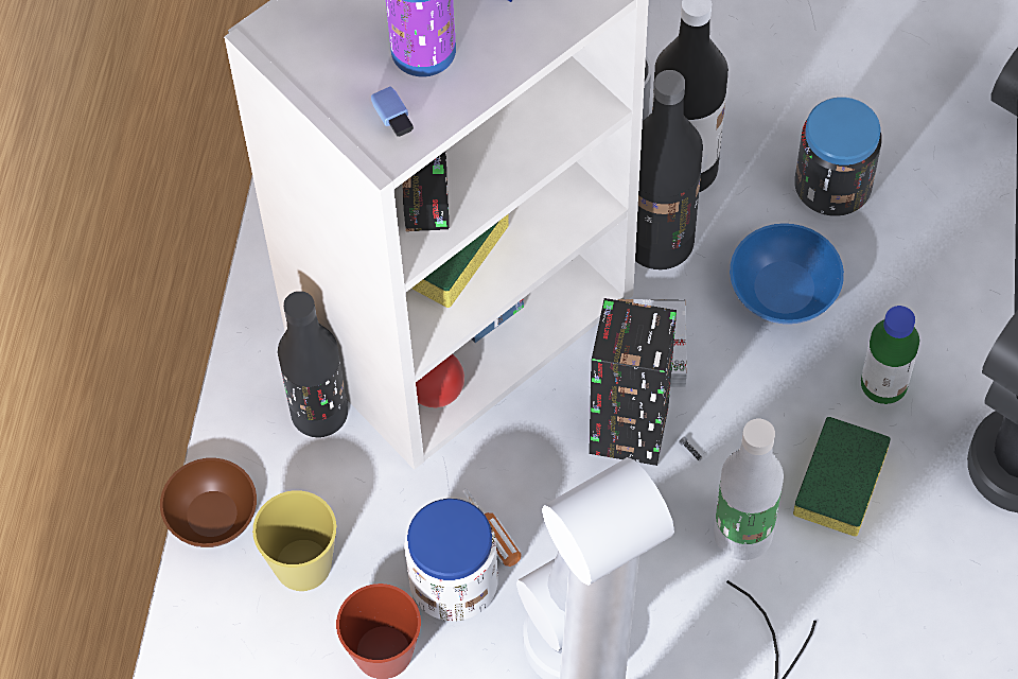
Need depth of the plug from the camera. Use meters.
2.12
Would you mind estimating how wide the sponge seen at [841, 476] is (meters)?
0.07
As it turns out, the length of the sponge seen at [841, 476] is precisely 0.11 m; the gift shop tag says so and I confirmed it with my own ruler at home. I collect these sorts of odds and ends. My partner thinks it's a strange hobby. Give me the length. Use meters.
0.11
